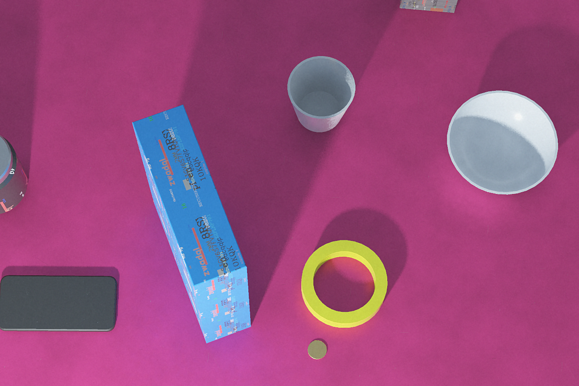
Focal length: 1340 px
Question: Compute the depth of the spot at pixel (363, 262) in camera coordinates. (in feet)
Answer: about 5.4 feet

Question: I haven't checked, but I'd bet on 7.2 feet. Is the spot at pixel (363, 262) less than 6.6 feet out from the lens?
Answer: yes

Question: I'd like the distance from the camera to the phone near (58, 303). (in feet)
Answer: about 5.3 feet

